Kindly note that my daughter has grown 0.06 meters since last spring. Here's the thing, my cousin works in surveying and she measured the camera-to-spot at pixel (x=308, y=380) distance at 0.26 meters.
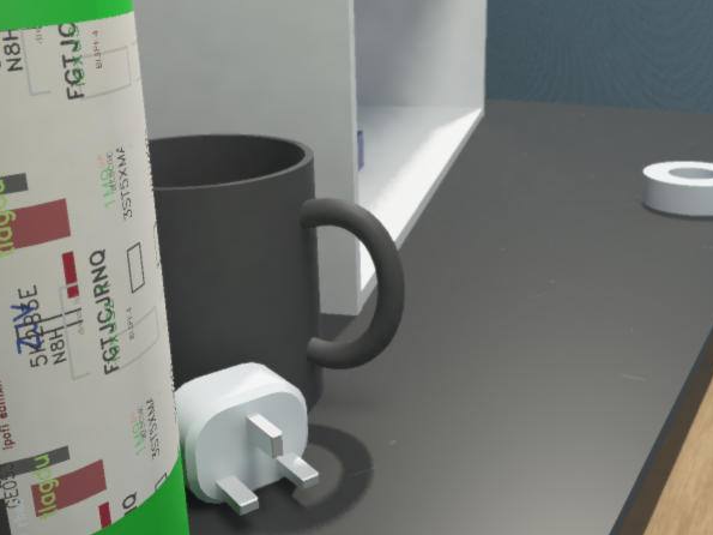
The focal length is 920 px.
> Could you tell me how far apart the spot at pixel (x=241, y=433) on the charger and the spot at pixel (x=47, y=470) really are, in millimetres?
68 mm
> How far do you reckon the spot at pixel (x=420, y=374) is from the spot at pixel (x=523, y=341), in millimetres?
42 mm
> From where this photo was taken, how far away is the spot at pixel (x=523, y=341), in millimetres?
303 mm
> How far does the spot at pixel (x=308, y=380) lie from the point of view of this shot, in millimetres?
260 mm
